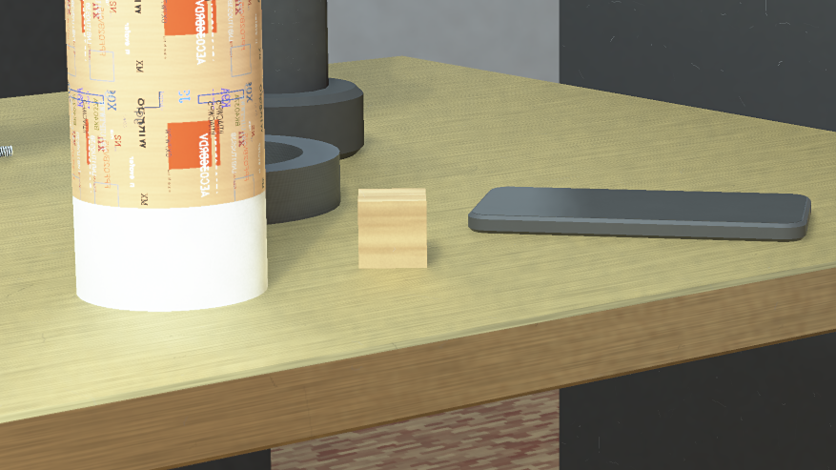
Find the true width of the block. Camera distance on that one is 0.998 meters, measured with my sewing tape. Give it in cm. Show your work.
Distance from the camera = 99.8 cm (from the question)
Opposite edges: (359, 228), (426, 227)
Apparent size = sqrt((426 - 359)^2 + (228 - 227)^2) = 67 px
Focal length: about 2440 px
True size = distance from the camera * apparent size / focal length = 99.8 * 67 / 2440 = 2.7 cm
